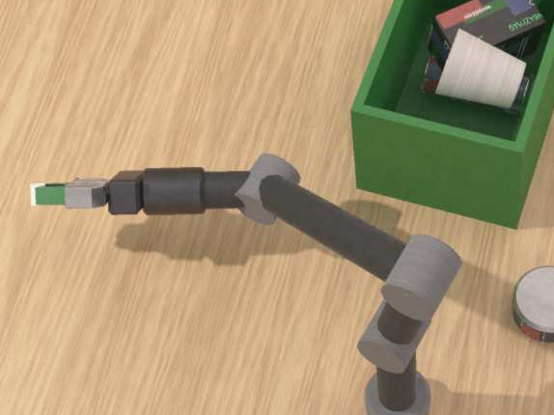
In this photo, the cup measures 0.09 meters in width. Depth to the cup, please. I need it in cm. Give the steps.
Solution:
Physical size = 9.0 cm (from the question)
Endpoints: (447, 61), (518, 86)
Size in pixels = √((518 - 447)² + (86 - 61)²) = 75 px
Focal length ≈ 1620 px
Depth = focal length · physical size / size in pixels = 1620 · 9.0 / 75 = 194.4 cm
